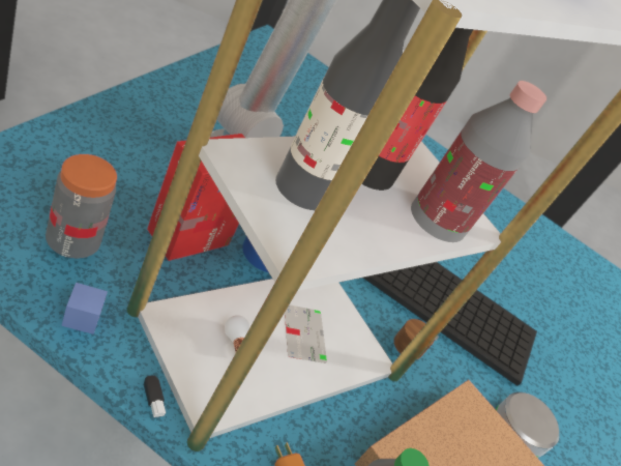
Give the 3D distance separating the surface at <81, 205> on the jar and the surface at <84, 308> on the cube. 11.7 cm
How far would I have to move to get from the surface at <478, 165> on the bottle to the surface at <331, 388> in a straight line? 35.4 cm
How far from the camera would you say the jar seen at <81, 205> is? 77.1 cm
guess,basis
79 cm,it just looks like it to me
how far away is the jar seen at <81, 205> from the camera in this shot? 77.1 cm
